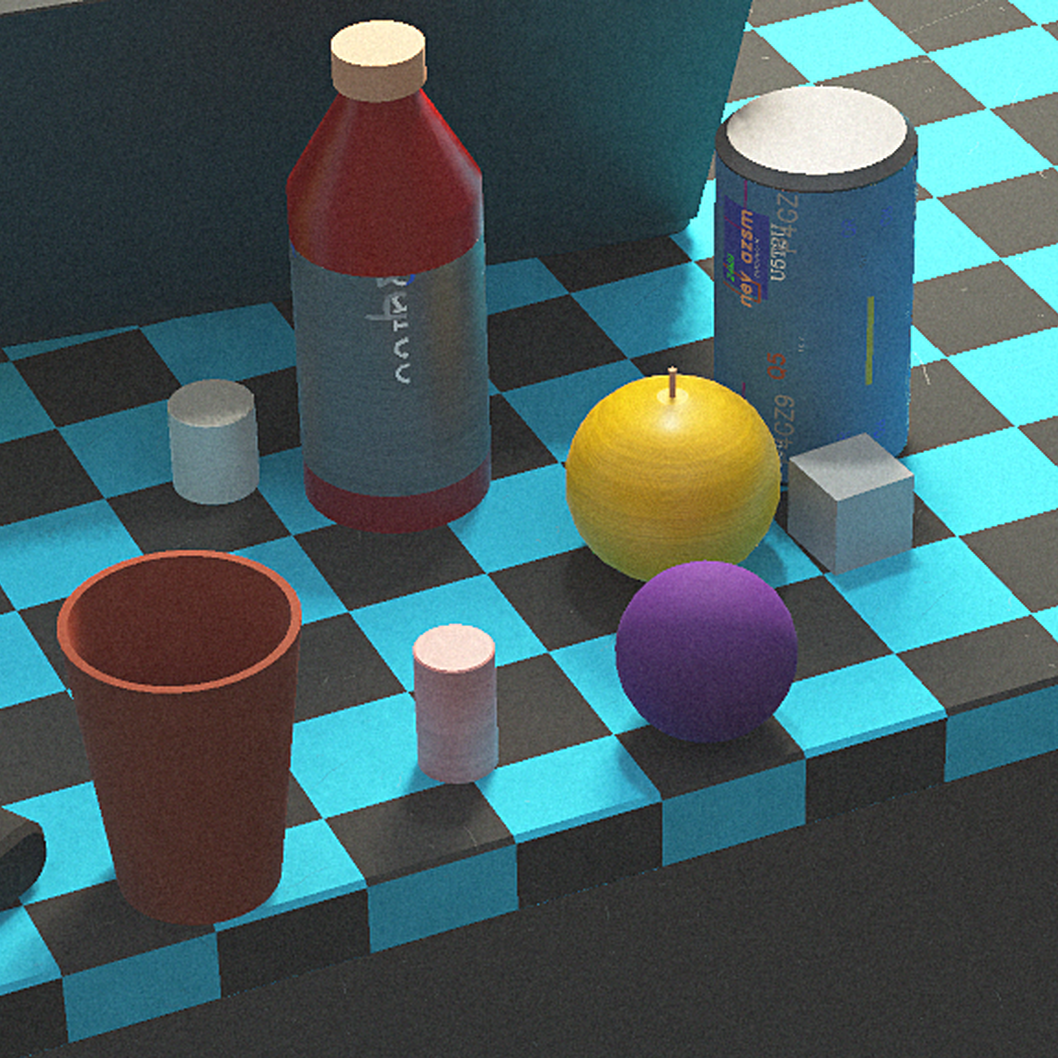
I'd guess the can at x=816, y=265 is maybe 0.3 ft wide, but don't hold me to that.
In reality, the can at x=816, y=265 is 0.2 ft wide.
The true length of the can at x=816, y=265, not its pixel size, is 0.4 ft.
